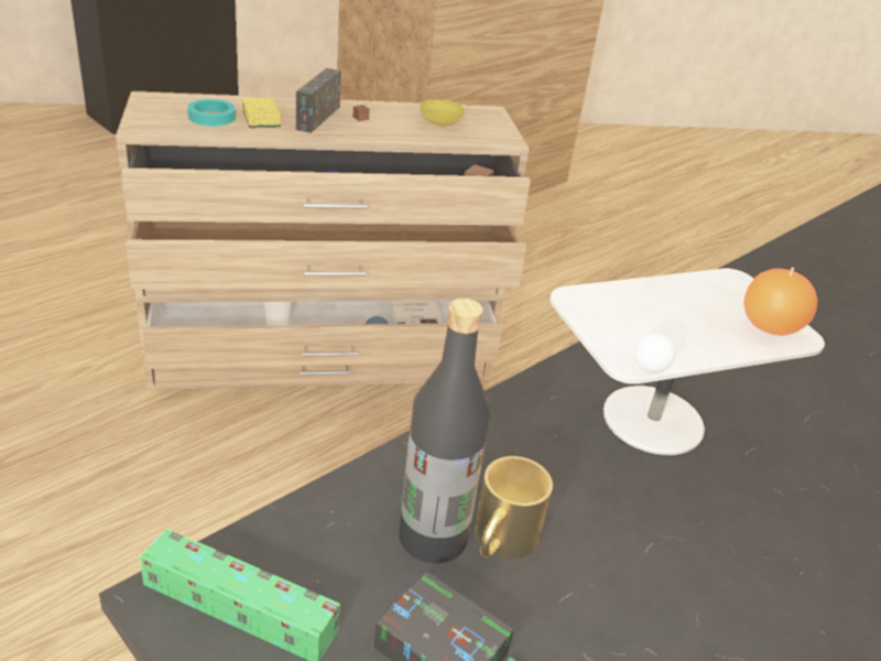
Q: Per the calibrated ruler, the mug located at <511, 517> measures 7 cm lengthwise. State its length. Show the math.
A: Real size ≈ 7.0 cm (as stated)
So the length is 7.0 cm.
